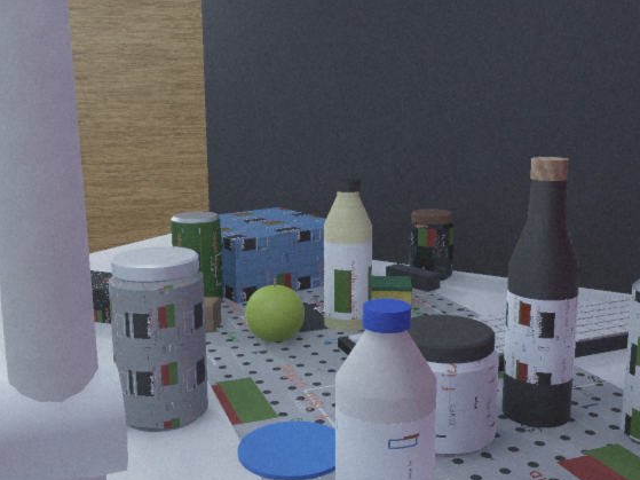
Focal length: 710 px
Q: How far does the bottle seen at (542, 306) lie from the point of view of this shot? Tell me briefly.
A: 23.6 inches or so.
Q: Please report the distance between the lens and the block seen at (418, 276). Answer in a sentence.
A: Its depth is about 41 inches.
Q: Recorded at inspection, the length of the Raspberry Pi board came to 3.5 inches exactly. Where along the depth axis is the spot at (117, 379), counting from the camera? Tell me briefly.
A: About 15 inches from the camera.
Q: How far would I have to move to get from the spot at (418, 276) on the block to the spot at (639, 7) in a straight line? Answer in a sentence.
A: They're about 20.6 inches apart.
